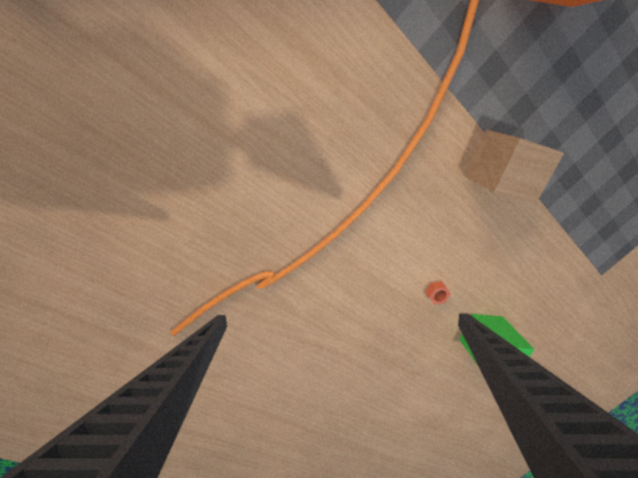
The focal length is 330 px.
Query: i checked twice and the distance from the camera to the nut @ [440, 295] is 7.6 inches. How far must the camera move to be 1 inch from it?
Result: 6.6 inches
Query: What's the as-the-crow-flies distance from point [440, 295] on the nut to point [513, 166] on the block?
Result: roughly 3.4 inches
